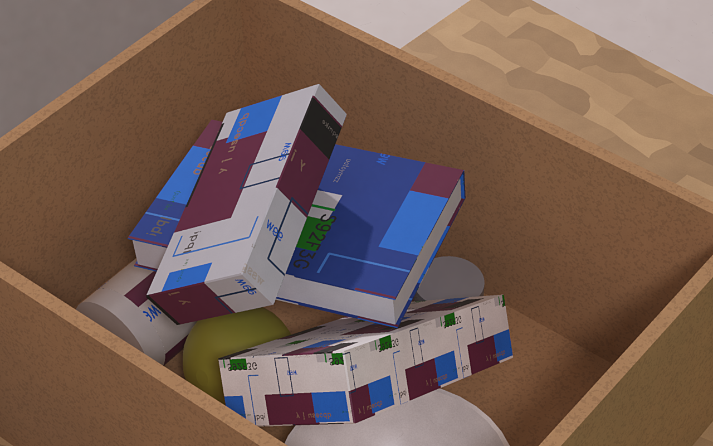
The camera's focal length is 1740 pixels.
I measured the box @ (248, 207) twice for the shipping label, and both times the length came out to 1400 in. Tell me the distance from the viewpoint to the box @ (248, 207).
39.3 in.
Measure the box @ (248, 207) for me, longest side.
It looks closer to 6 in, so I'd double-check that 1400 in.
